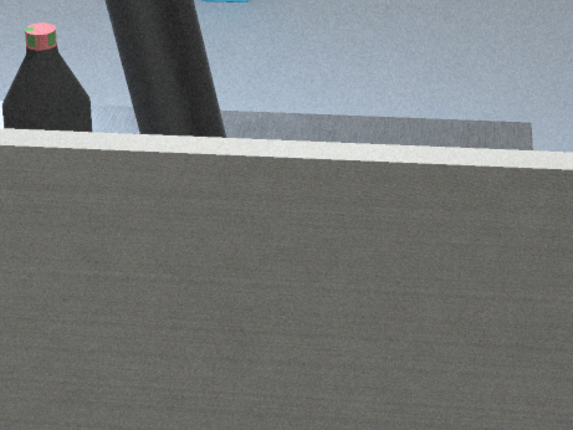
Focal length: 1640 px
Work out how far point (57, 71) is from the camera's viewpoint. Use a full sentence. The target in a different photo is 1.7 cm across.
Relative to the camera, point (57, 71) sits at a depth of 159.1 cm.
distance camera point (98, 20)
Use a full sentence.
Along the camera's viewing axis, point (98, 20) is 424.3 cm out.
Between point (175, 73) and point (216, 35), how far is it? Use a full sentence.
Measured point to point, point (216, 35) and point (175, 73) are 281.7 cm apart.
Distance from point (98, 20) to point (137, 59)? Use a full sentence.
Taking depth into account, point (137, 59) and point (98, 20) are 293.6 cm apart.
